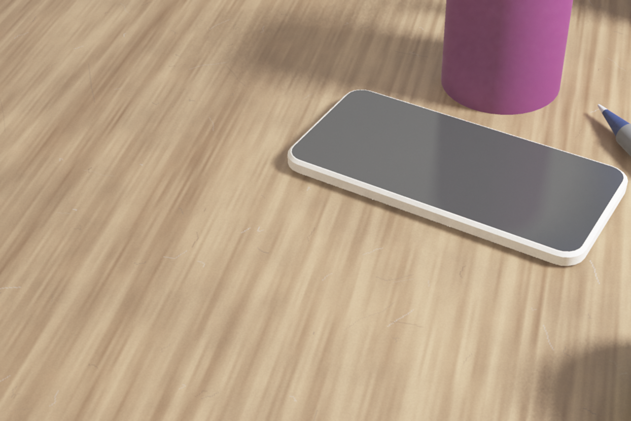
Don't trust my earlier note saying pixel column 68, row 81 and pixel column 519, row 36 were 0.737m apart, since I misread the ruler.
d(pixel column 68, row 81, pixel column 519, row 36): 0.25m
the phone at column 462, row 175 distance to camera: 0.535m
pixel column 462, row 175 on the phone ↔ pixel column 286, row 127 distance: 0.103m
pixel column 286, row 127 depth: 0.583m
